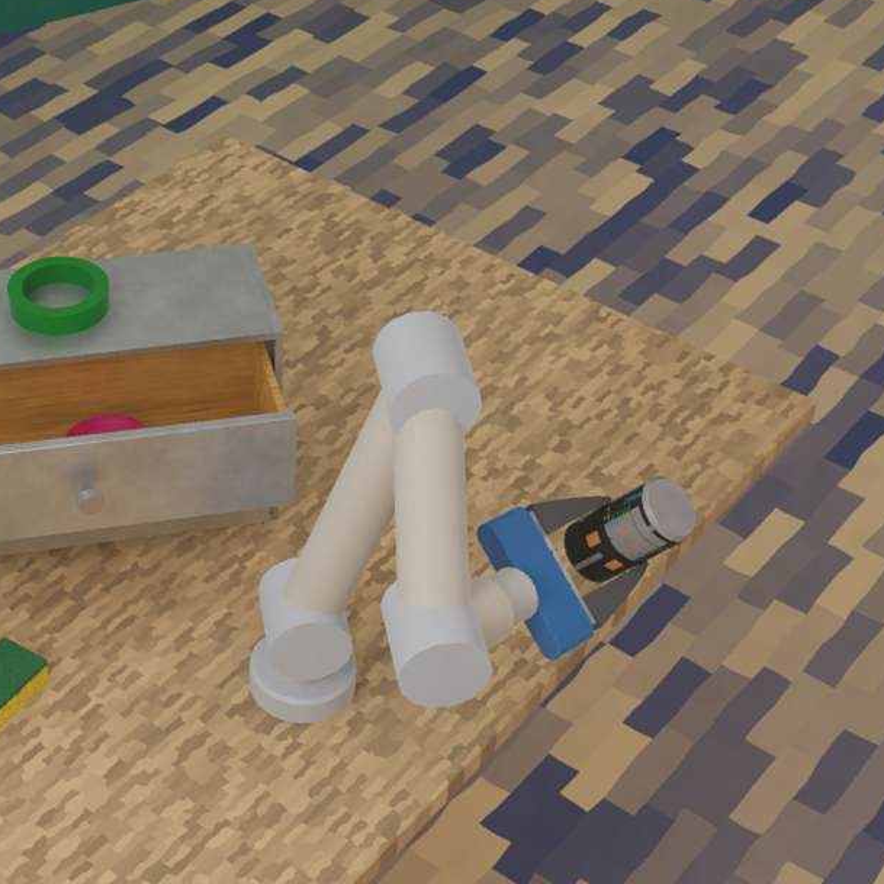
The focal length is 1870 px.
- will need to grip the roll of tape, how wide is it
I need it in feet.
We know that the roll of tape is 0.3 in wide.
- Roughly 0.3 ft. The 0.3 in figure must have the wrong number or unit.
